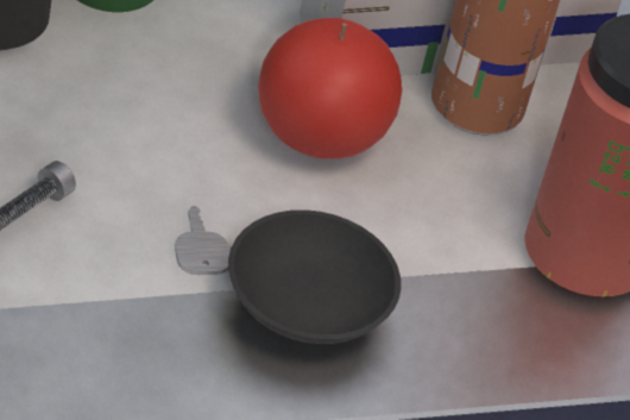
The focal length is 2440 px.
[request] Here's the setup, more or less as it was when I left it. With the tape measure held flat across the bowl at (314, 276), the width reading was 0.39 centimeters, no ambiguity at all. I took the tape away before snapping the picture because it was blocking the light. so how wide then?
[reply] That 0.39 centimeters doesn't fit this picture. I'd estimate 9 centimeters.
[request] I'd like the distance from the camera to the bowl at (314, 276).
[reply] It's roughly 125 centimeters from the lens.
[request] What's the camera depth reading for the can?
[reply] Approximately 128 centimeters.
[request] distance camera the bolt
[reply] 126 centimeters.
